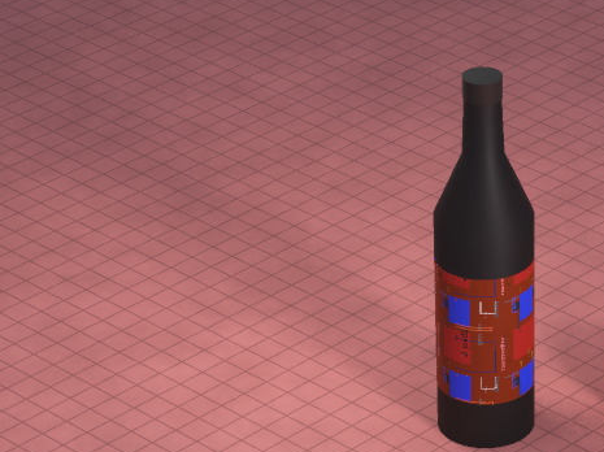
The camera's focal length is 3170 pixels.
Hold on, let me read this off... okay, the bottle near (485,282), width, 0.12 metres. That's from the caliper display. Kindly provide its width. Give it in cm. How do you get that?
Actual size ≈ 12.0 cm (given)
So the width is 12.0 cm.
